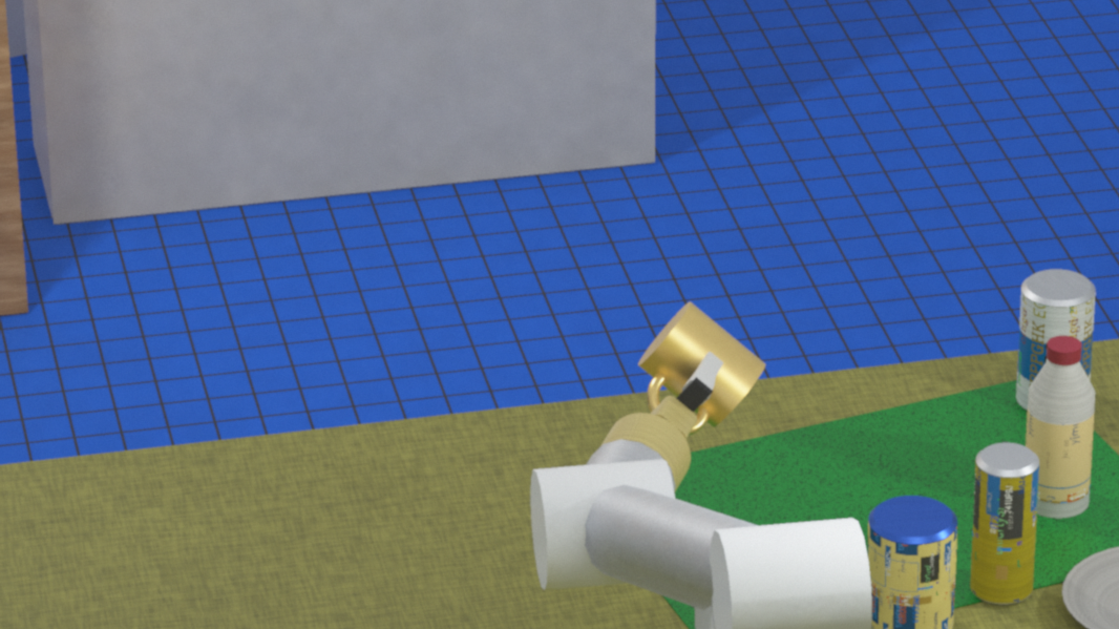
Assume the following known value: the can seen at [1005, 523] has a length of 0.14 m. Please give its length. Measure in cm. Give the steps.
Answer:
Physical size ≈ 14.0 cm (as stated)
So the length is 14.0 cm.
